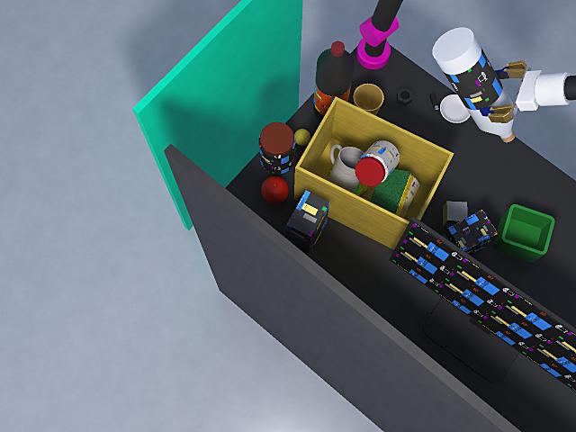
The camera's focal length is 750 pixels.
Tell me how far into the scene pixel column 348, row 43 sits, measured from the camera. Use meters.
3.02
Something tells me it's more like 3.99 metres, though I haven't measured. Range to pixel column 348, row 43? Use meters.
3.02
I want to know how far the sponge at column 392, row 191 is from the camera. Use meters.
1.78
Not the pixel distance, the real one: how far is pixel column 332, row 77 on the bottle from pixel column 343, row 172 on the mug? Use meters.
0.22
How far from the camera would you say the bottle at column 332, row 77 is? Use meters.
1.73
